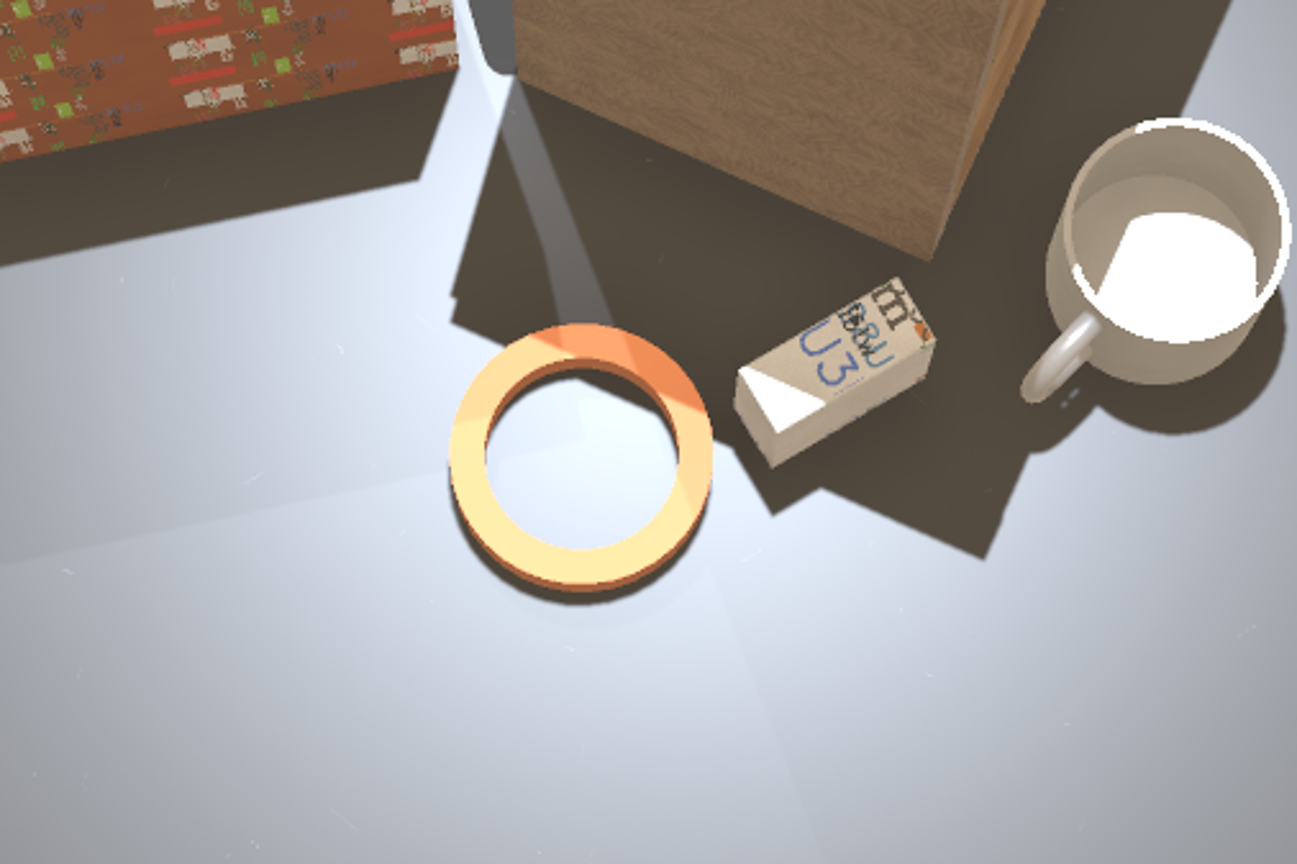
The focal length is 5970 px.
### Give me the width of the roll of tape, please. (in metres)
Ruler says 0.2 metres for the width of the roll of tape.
0.2

